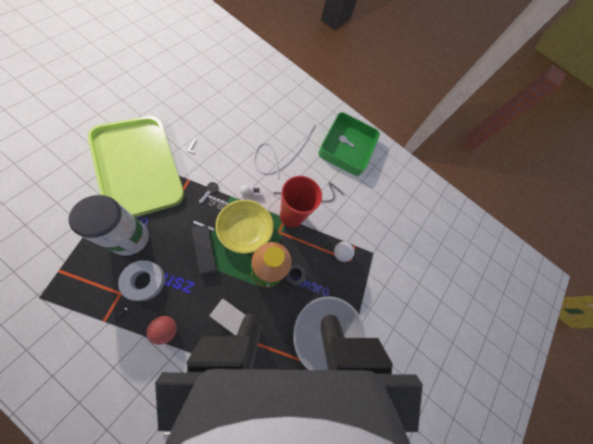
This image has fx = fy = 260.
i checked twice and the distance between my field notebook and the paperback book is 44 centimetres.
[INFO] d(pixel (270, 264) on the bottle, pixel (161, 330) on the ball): 20.3 centimetres
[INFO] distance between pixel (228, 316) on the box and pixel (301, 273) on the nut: 16.4 centimetres
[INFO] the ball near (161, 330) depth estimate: 39.8 centimetres
